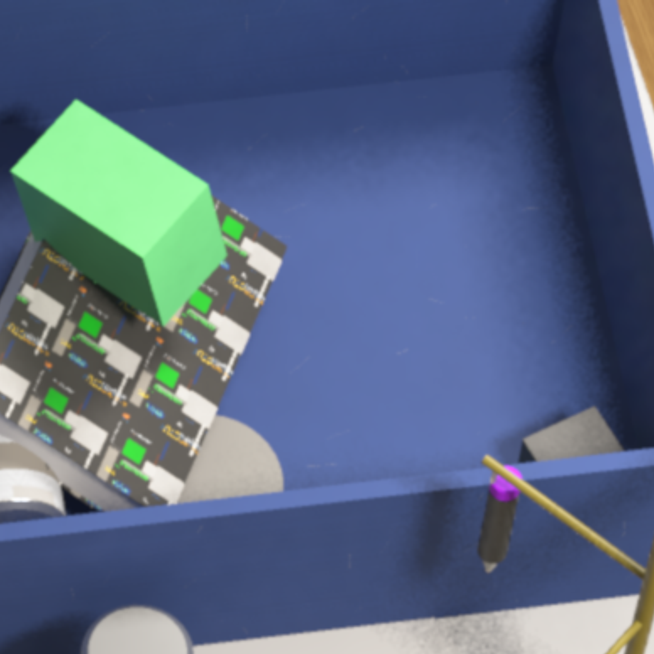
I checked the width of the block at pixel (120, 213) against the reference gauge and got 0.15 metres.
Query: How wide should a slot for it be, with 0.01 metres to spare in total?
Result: 0.16 metres
